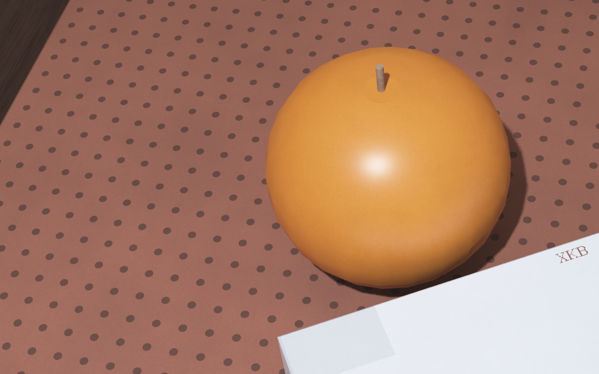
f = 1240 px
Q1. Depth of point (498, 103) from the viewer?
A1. ~487 millimetres.

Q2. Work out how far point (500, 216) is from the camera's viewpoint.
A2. ~452 millimetres.

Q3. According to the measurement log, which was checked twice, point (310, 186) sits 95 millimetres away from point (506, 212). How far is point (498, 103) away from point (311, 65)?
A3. ~79 millimetres.

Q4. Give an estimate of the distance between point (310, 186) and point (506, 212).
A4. 95 millimetres.

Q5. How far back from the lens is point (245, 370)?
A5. ~423 millimetres.

